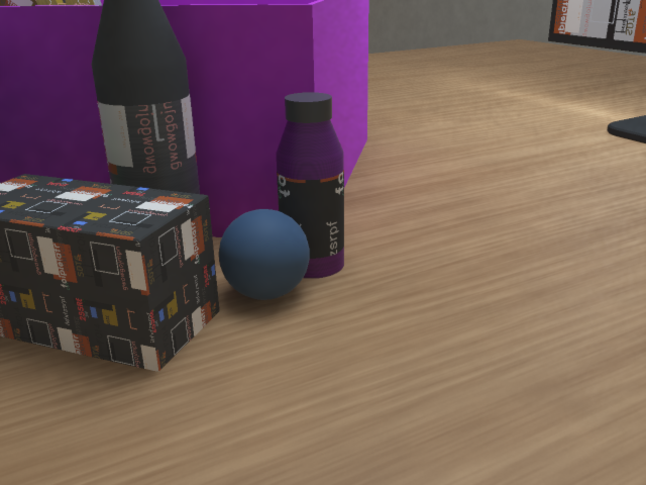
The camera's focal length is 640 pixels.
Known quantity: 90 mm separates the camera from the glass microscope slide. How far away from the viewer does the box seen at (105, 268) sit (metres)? 0.318
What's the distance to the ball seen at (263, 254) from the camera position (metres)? 0.371
